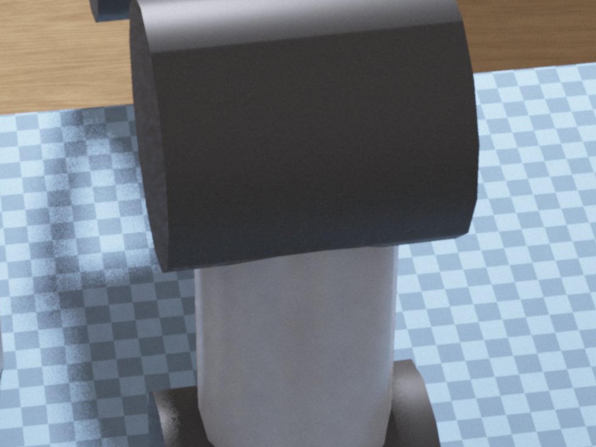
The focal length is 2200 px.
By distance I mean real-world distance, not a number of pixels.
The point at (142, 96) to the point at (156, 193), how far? Approx. 3.9 cm
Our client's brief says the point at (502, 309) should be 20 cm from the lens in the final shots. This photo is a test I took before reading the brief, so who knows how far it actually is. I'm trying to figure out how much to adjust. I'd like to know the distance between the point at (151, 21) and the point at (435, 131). Approx. 11.1 cm
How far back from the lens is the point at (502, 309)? Approx. 123.1 cm
